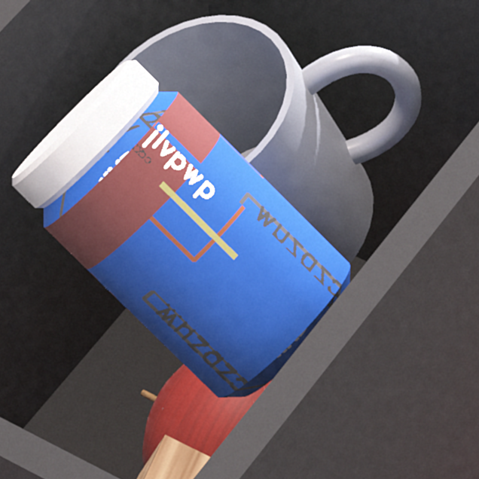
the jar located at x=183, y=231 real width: 6.6 cm
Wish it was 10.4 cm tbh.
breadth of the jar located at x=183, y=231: 6.6 cm
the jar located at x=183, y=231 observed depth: 96.8 cm
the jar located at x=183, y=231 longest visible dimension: 11.4 cm
